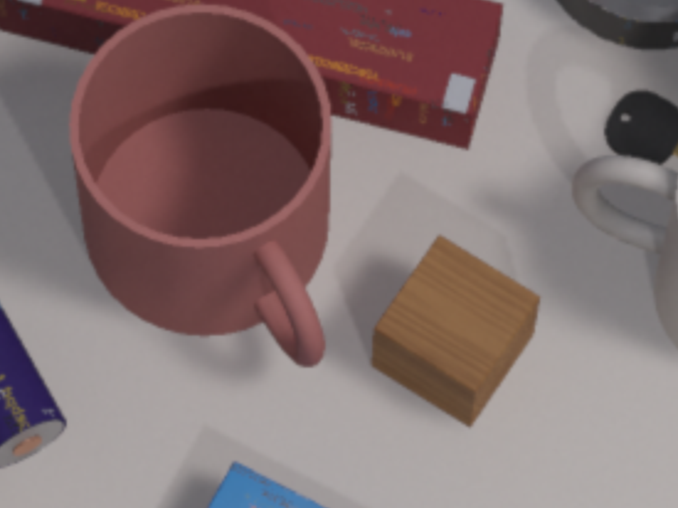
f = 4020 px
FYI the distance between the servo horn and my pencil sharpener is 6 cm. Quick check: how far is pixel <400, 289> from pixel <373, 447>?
6 cm
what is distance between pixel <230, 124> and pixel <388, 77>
7 cm
